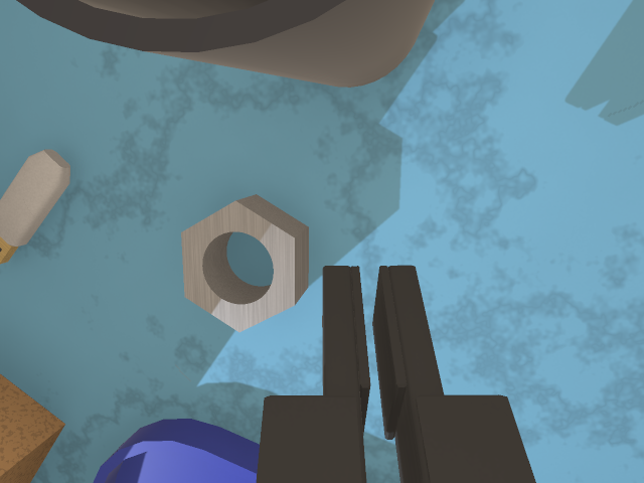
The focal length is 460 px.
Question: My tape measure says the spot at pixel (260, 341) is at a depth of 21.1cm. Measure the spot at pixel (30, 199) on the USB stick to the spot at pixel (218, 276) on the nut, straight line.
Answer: Straight line: 9.5cm.

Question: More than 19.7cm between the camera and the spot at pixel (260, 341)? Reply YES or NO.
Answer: YES

